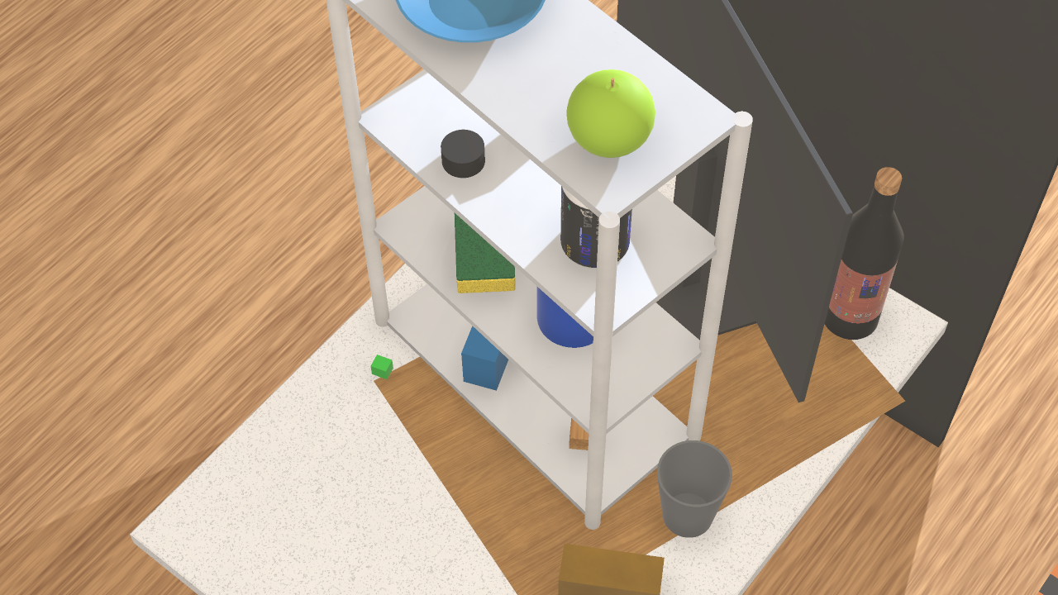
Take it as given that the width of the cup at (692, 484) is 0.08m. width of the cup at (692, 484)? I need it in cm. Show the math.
Physical size = 8.0 cm (given)
No estimate is needed, so the answer is 8.0 cm.
